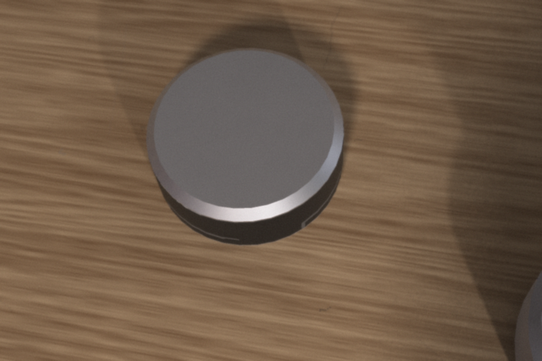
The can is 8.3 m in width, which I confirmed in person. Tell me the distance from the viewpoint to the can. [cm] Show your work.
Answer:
8.3 m can't be right, so I'll go by the picture.
Actual size ≈ 8.3 cm
Edge pixels: (147, 146), (343, 146)
Size in the image = 343 - 147 = 196 px
Focal length ≈ 890 px
Distance from the camera = focal length × actual size / size in the image = 890 × 8.3 / 196 = 37.7 cm
